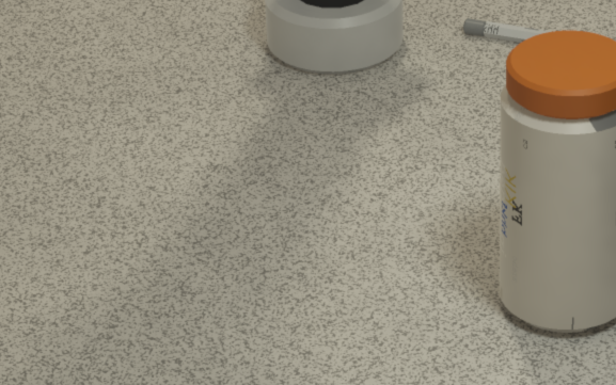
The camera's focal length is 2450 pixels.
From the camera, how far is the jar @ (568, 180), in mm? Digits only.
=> 1087
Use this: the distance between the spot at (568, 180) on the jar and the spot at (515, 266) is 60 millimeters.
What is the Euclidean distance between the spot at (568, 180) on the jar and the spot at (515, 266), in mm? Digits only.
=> 60
